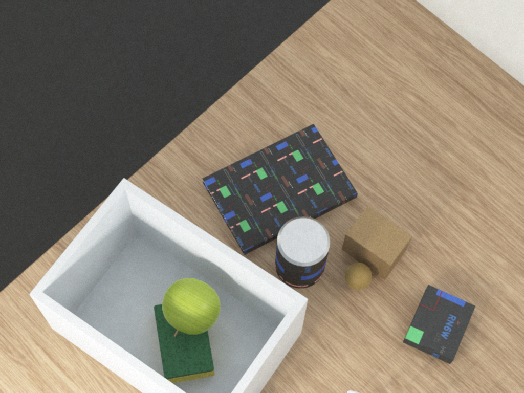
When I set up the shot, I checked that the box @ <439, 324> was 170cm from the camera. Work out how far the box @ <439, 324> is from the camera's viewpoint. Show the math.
Depth ≈ 170.0 cm (as stated)
Answer: 170.0 cm
